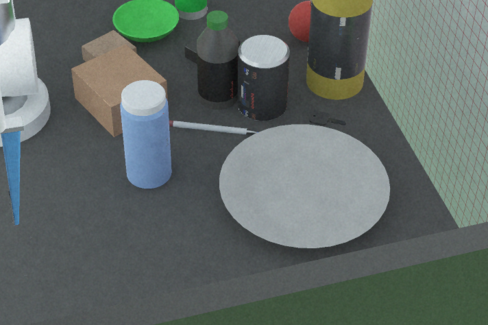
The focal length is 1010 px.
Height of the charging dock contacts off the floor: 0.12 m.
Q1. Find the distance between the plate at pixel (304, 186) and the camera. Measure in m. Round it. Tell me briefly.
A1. It's roughly 1.4 m from the lens.

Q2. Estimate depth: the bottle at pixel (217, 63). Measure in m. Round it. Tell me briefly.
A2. 1.4 m or so.

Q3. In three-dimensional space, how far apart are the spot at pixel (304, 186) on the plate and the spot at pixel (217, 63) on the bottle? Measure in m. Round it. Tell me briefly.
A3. It comes to 0.2 m.

